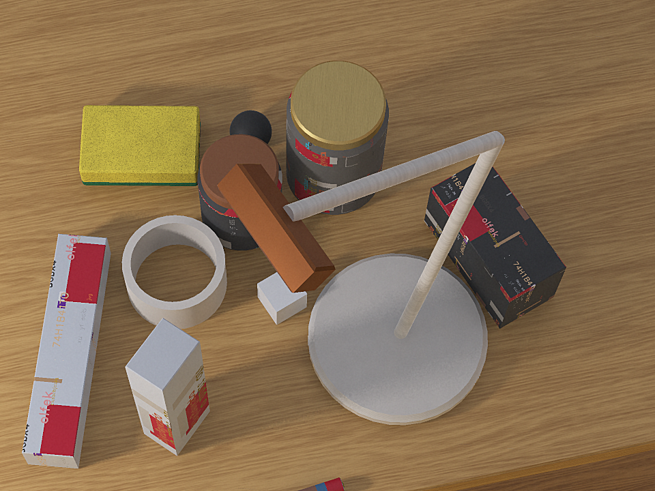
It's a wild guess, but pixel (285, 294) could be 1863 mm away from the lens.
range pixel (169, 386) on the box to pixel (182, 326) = 199 mm
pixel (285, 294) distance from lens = 1380 mm
